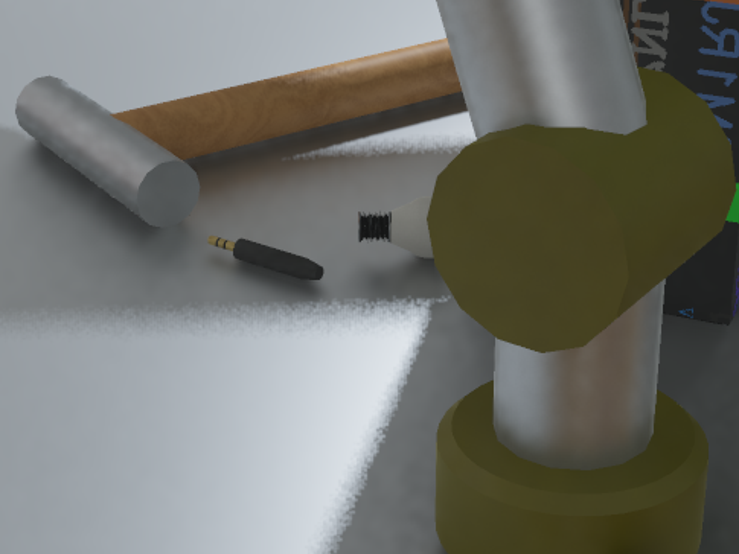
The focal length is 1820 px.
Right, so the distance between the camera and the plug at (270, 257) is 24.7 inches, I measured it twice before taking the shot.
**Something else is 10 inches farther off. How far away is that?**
34.7 inches

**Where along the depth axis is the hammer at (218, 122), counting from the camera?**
28 inches

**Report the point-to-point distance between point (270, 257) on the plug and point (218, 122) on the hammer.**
4 inches

